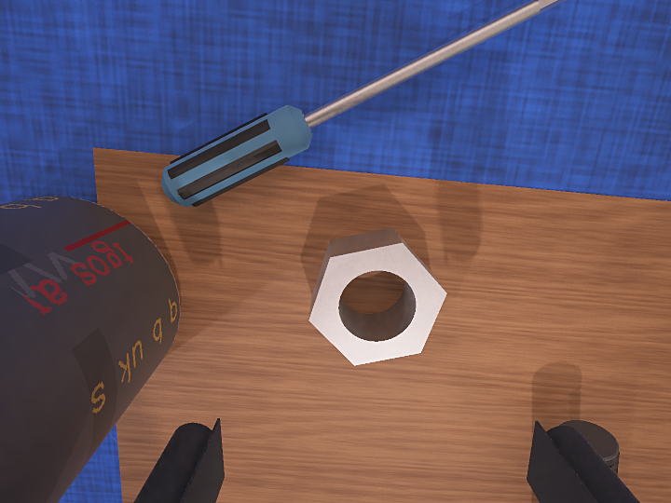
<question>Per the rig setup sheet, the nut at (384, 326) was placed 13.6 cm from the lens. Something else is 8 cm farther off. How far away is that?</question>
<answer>21.6 cm</answer>
